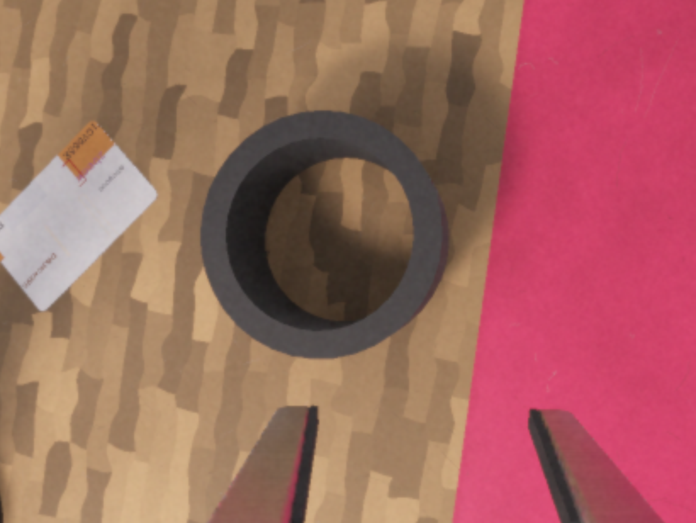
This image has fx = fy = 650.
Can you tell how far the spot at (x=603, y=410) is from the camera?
11 inches, roughly.

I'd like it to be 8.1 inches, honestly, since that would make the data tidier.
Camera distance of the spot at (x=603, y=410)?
It's about 11 inches away.

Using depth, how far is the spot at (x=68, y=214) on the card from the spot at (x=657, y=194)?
It's about 11 inches.

